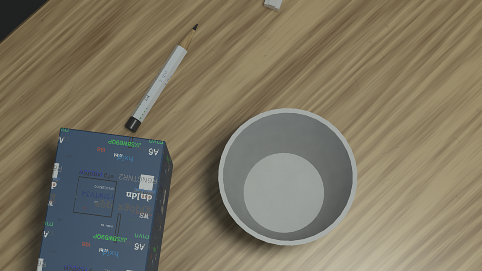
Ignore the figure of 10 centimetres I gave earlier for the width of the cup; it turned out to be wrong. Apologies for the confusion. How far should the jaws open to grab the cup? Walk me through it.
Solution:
Depth ≈ 76.8 cm
Edge pixels: (218, 176), (357, 176)
Span in pixels = 357 − 218 = 139 px
Focal length ≈ 1180 px
Actual span = depth × span in pixels / focal length = 76.8 × 139 / 1180 = 9.0 cm
